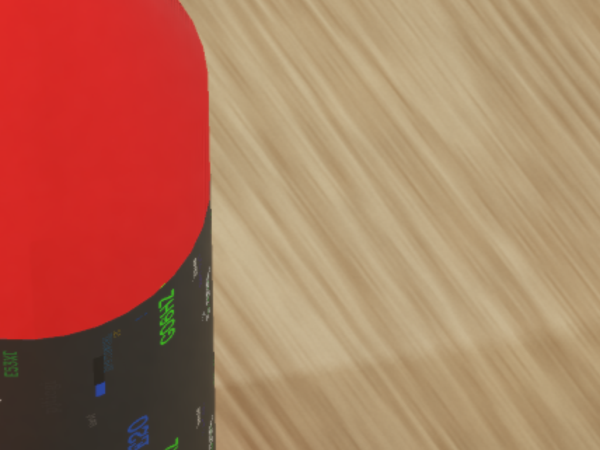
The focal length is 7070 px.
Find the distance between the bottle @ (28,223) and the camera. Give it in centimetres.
140 cm.
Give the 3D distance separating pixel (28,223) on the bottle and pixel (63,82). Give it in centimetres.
3 cm.
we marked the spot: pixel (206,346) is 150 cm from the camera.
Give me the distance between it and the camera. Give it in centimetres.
150 cm.
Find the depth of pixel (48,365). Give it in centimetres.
145 cm.
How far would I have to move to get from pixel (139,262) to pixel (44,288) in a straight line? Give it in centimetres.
2 cm.
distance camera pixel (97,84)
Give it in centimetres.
140 cm.
